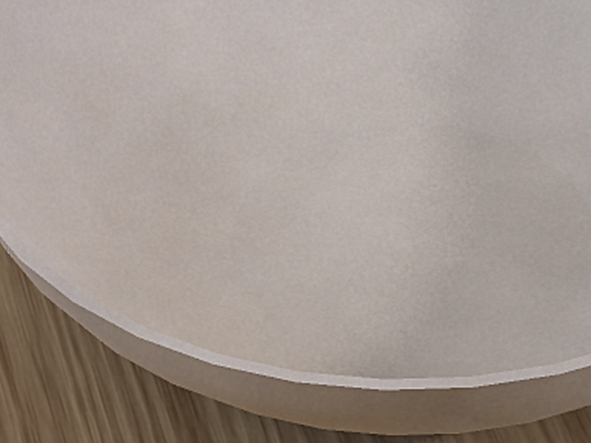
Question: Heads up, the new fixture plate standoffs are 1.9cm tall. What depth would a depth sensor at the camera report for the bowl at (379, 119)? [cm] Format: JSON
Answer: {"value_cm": 87.4}

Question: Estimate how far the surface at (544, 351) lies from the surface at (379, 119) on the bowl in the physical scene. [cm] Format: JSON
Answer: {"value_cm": 8.6}

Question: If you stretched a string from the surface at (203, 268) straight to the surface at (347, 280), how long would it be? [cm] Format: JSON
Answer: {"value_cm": 3.1}

